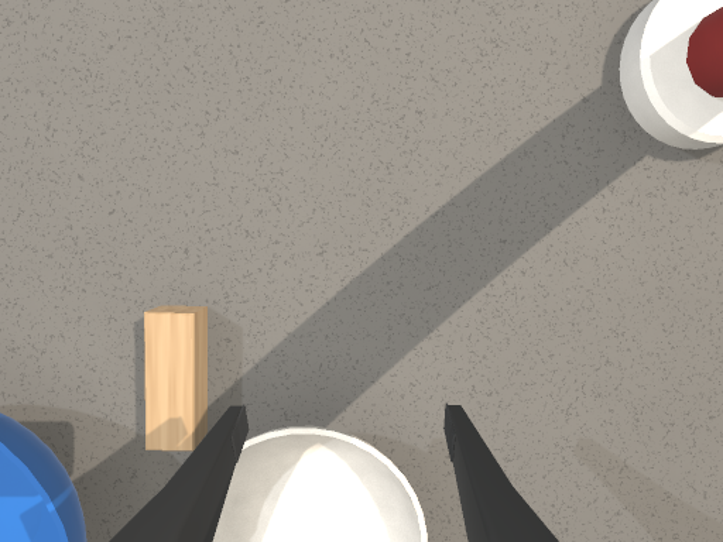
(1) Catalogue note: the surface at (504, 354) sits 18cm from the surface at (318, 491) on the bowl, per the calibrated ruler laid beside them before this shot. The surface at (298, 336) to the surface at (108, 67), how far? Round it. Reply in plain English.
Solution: The direct distance between the surface at (298, 336) and the surface at (108, 67) works out to 24cm.
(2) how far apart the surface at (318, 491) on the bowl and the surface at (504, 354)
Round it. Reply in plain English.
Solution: In the real scene, the surface at (318, 491) on the bowl and the surface at (504, 354) are separated by 18cm, point to point.
